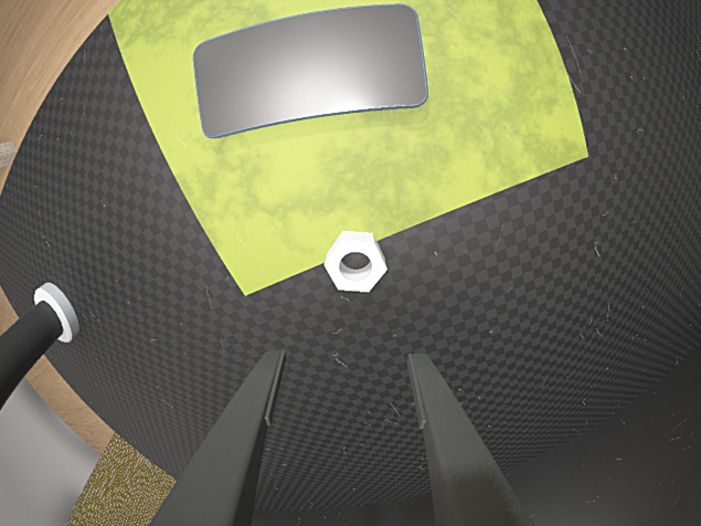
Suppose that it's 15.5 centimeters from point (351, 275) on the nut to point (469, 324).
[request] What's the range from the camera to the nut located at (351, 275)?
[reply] 27.7 centimeters
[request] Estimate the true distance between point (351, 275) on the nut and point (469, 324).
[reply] 15.5 centimeters
